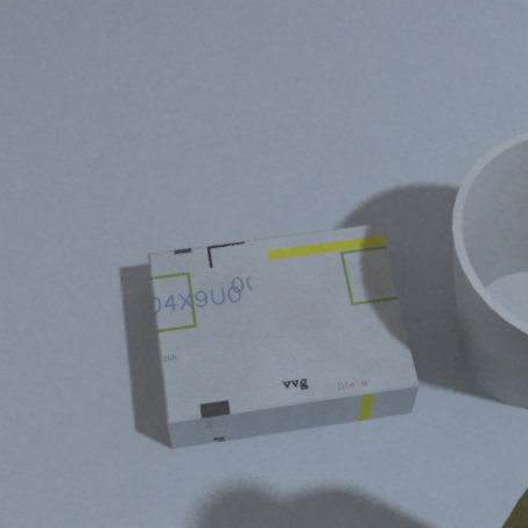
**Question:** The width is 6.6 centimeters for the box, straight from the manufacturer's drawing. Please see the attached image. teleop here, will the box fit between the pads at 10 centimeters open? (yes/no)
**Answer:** yes

